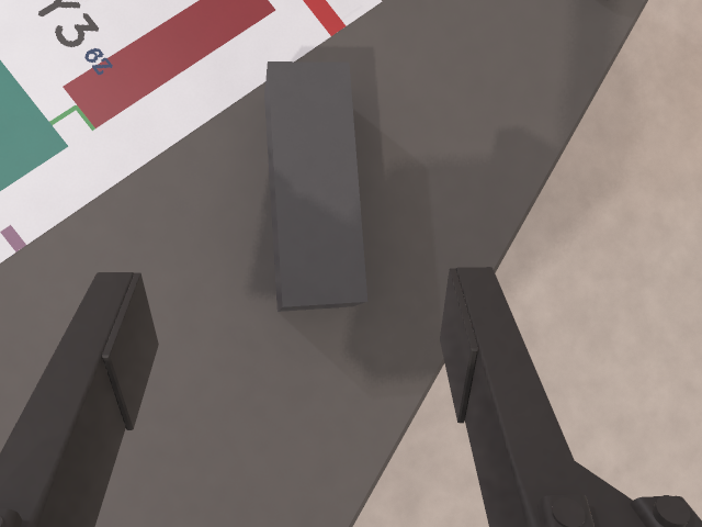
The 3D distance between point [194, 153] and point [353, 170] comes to 65mm.
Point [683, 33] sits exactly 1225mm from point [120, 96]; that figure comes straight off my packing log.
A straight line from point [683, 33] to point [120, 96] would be 1225mm long.
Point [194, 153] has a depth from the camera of 233mm.
